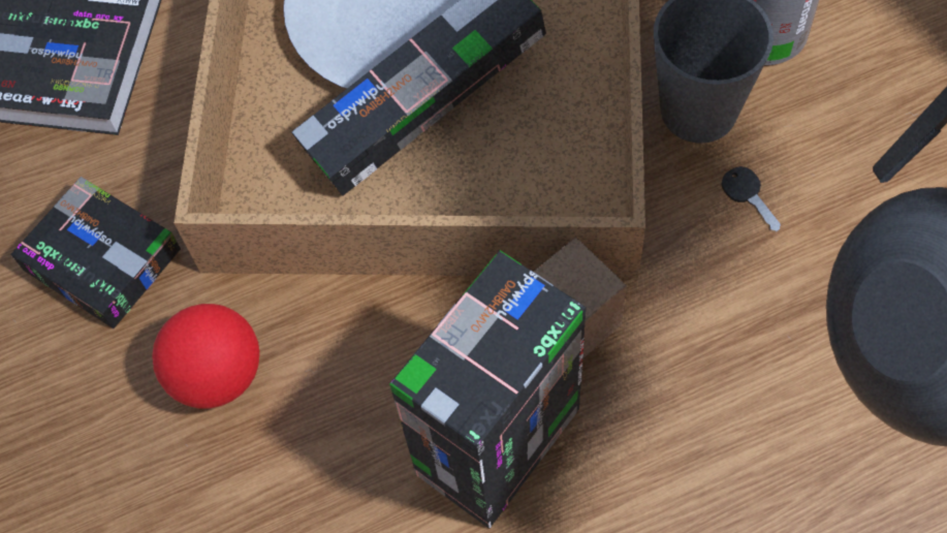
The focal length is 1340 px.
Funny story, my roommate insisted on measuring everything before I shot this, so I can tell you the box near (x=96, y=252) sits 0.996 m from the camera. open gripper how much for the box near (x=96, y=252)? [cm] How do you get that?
Depth ≈ 99.6 cm (as stated)
Opposite edges: (44, 217), (150, 285)
Span in pixels = √((150 − 44)² + (285 − 217)²) = 126 px
Physical span = depth × span in pixels / focal length = 99.6 × 126 / 1340 = 9.4 cm
